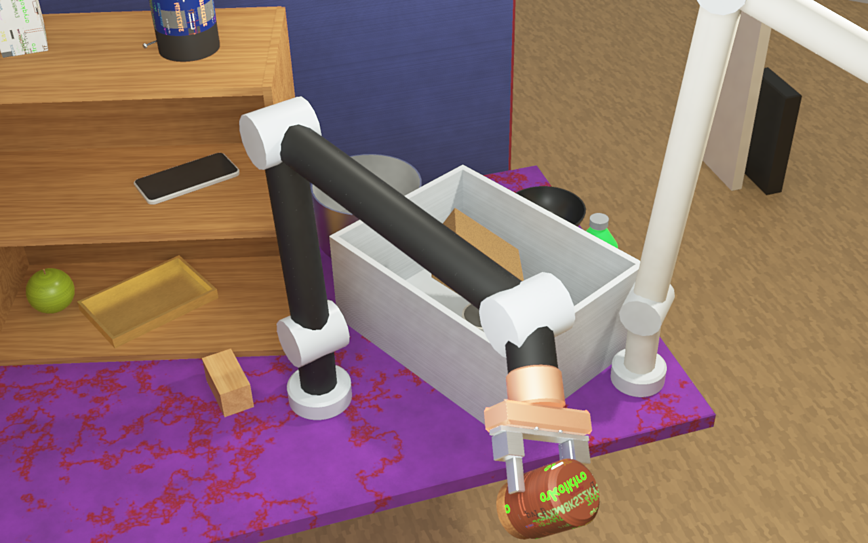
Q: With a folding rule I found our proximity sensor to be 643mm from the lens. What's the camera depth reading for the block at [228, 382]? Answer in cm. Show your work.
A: True span ~ 10.2 cm
Opposite edges: (214, 354), (242, 410)
Apparent span = sqrt((242 - 214)**2 + (410 - 354)**2) = 63 px
Focal length ~ 1090 px
Distance = focal length * true span / apparent span = 1090 * 10.2 / 63 = 176.5 cm
